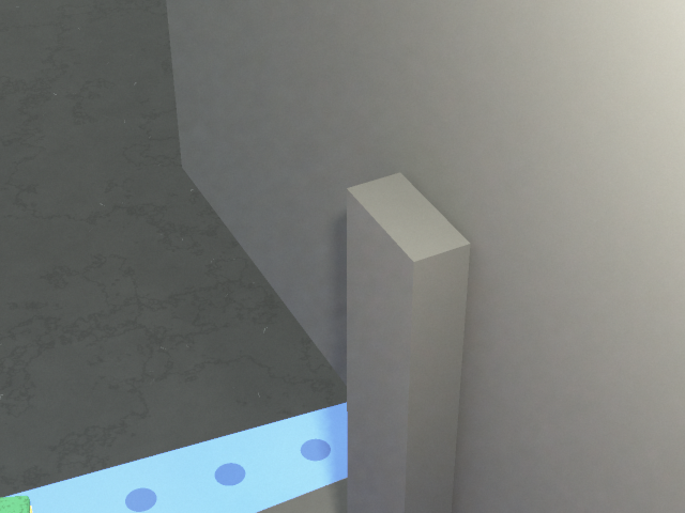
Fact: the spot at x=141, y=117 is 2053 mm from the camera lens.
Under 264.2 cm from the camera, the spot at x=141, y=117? Yes.
